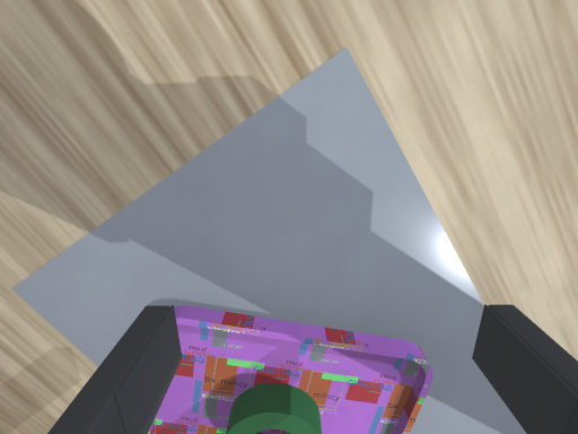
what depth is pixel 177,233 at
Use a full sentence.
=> The camera depth at pixel 177,233 is 154 mm.
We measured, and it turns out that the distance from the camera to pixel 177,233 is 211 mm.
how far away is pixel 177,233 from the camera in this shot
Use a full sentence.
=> Measured from the camera, pixel 177,233 is 211 mm away.
